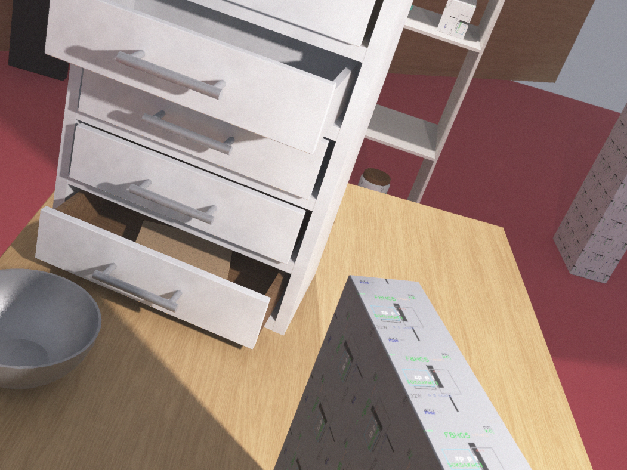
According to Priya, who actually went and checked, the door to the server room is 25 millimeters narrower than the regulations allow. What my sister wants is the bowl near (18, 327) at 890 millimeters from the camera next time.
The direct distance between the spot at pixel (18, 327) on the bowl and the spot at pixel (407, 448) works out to 539 millimeters.
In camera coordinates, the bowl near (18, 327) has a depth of 813 millimeters.
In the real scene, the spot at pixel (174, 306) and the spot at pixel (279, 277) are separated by 150 millimeters, point to point.
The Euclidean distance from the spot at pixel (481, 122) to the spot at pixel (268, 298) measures 3520 millimeters.
